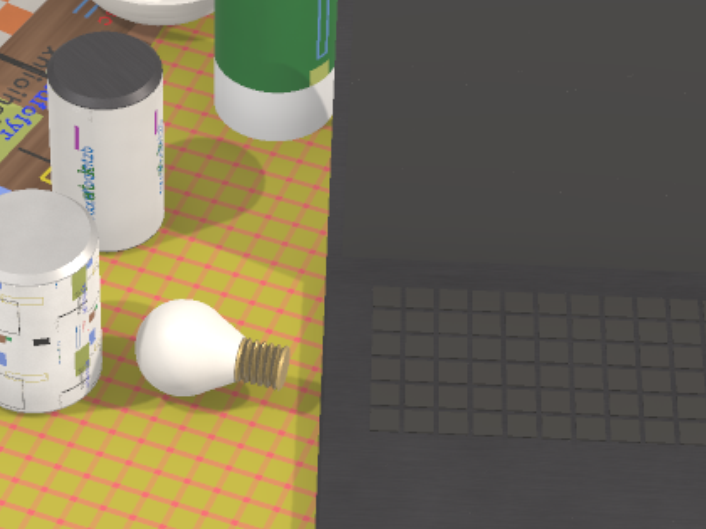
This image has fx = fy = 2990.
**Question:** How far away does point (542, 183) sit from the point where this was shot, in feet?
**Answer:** 5.6

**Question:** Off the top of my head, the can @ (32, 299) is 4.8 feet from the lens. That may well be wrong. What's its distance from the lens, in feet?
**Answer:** 5.3

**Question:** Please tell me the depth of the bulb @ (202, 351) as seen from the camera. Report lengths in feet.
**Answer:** 5.4

